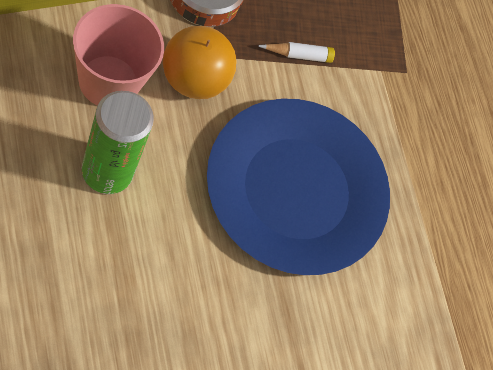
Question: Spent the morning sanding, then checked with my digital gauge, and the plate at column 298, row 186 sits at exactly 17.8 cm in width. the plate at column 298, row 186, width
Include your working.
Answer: Physical size = 17.8 cm (your figure)
So the width is 17.8 cm.
